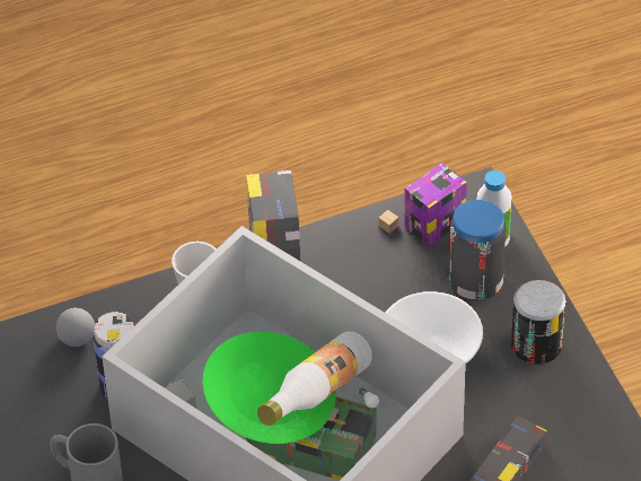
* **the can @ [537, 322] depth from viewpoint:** 12.4 ft.
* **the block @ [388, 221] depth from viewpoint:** 13.2 ft.
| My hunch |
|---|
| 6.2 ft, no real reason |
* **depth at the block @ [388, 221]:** 13.2 ft.
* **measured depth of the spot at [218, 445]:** 11.9 ft.
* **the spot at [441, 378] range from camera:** 11.9 ft.
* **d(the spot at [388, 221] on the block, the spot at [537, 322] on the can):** 1.1 ft.
